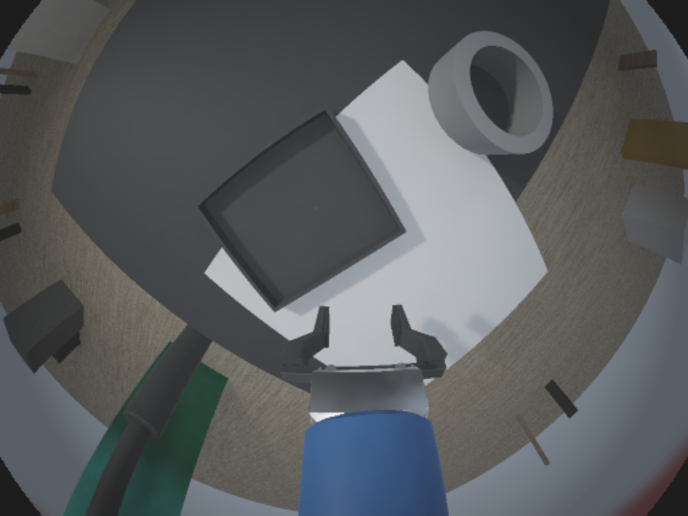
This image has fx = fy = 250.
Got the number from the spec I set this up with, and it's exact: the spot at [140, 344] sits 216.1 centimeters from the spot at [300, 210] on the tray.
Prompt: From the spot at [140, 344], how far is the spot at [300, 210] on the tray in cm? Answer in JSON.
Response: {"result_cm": 216.1}

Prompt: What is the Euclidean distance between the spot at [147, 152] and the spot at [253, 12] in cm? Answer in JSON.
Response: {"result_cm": 18.8}

